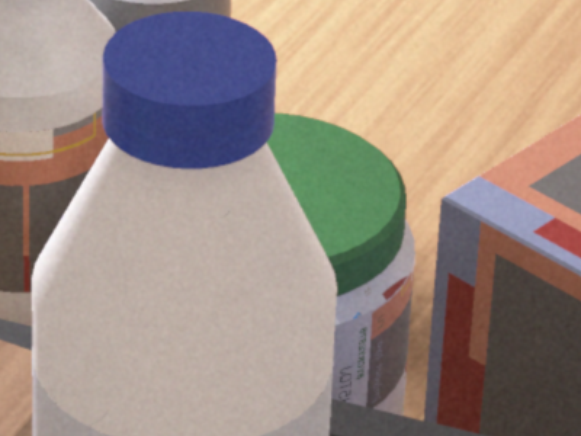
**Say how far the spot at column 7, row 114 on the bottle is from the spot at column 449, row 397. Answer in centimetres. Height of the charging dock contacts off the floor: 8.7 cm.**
23.7

